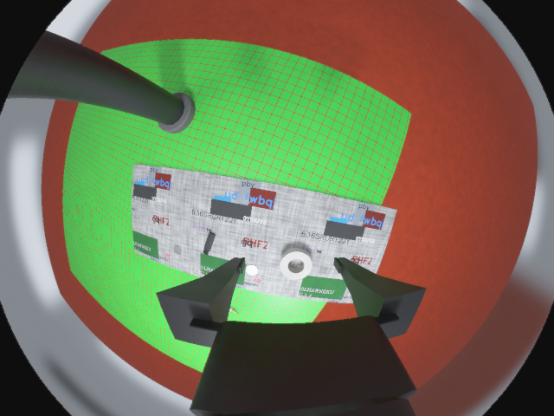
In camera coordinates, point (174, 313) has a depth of 0.07 m.
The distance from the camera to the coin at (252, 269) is 0.362 m.
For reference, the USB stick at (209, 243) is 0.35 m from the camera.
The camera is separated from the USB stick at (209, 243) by 0.35 m.
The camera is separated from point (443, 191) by 0.987 m.
